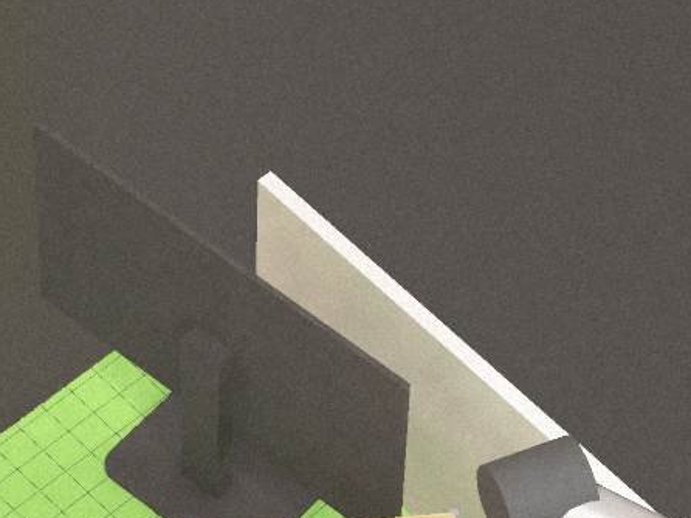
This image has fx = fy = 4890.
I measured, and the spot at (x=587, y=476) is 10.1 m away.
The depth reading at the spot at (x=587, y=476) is 10.1 m.
